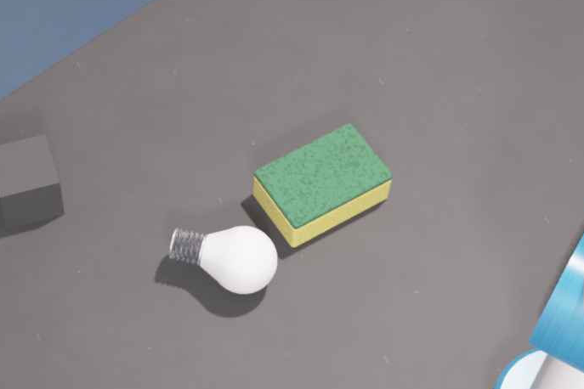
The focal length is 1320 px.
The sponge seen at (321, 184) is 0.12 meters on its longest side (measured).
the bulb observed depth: 1.21 meters
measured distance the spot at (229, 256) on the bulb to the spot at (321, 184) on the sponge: 0.13 meters
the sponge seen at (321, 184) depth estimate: 1.27 meters
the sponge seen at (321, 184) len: 0.12 meters
